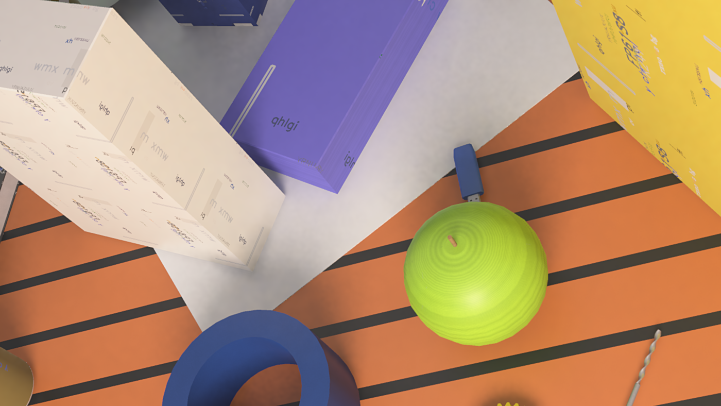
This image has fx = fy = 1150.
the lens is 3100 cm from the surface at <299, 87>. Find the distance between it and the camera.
About 79.3 cm, going by the photo. Is 3100 cm a typo?

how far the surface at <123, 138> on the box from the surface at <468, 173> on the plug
~22.7 cm

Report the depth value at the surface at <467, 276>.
~63.5 cm

